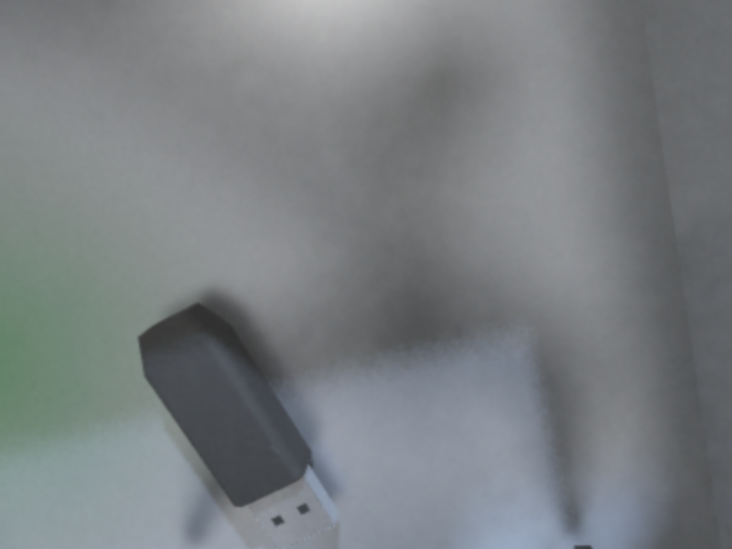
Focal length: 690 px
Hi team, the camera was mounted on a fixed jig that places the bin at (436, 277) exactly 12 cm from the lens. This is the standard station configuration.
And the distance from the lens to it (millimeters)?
120

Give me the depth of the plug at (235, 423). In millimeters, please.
120

